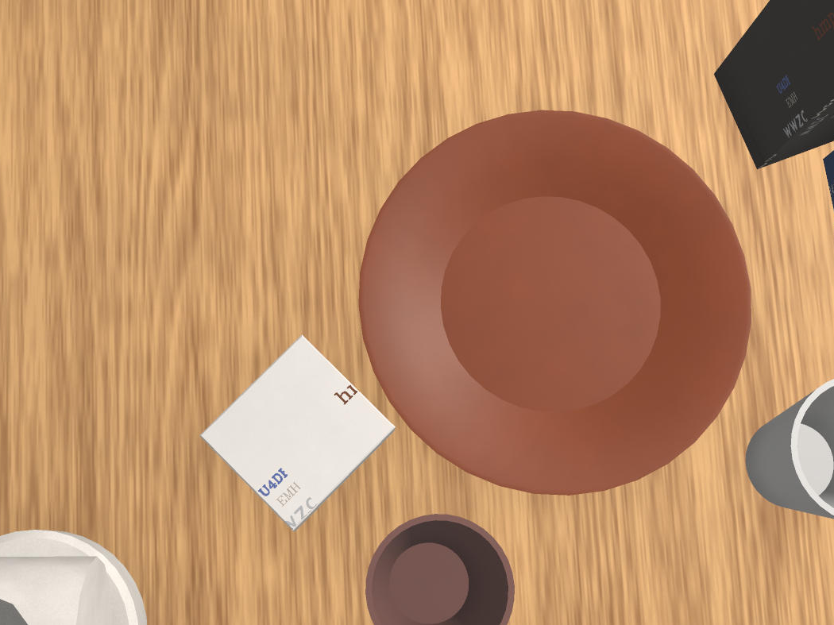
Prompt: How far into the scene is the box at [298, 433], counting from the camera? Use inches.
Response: 26

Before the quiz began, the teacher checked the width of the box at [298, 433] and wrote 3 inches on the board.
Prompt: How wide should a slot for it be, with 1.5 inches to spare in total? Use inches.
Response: 4.5

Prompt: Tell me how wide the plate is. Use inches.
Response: 8.5

